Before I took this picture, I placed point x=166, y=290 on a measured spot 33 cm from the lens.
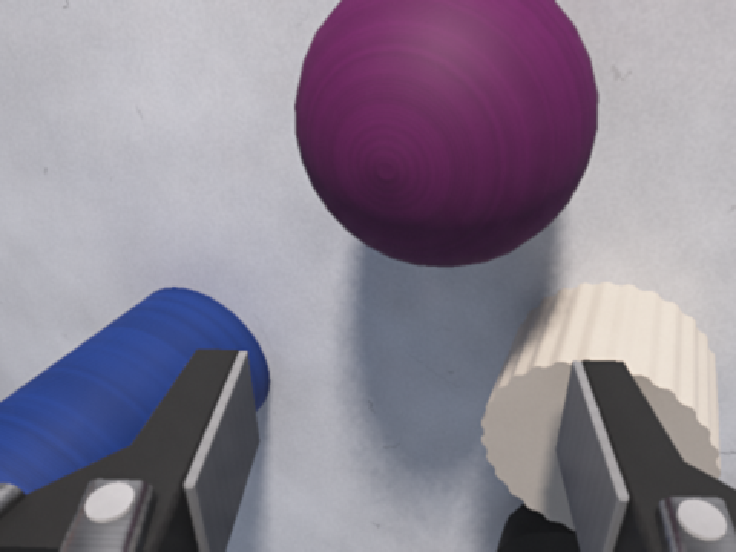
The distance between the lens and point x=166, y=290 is 33 cm.
